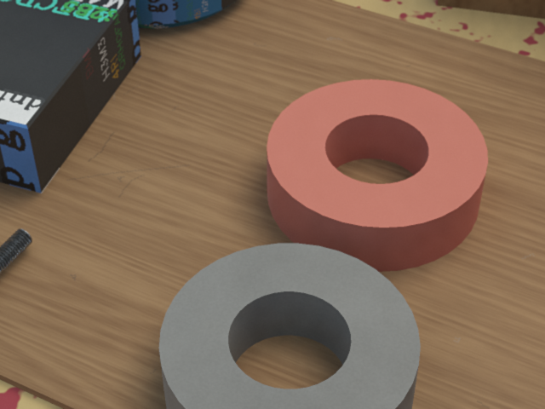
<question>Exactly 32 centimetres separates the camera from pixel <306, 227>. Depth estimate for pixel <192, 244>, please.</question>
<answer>33 centimetres</answer>
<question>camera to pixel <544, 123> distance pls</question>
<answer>37 centimetres</answer>
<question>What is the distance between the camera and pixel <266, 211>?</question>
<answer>34 centimetres</answer>
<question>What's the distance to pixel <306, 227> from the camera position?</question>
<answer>32 centimetres</answer>
